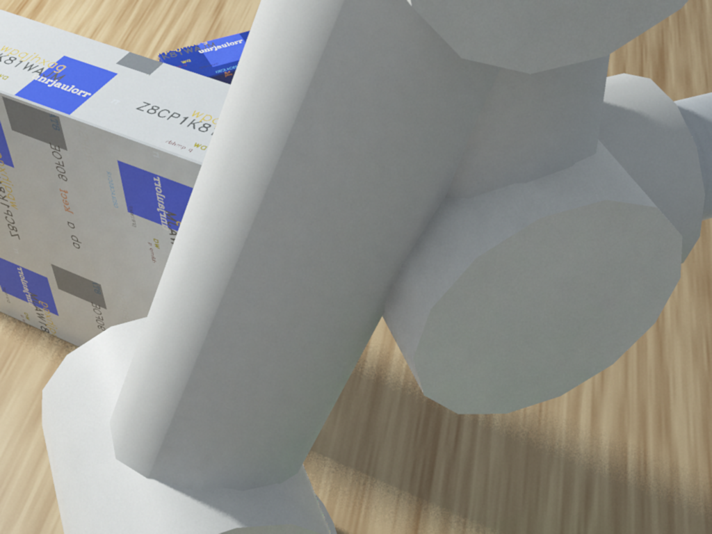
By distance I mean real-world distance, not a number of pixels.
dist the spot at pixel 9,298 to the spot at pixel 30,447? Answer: 10 cm
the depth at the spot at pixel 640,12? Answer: 26.7 cm
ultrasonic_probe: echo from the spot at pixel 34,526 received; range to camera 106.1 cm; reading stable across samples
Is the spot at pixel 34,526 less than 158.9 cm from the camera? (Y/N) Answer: Y
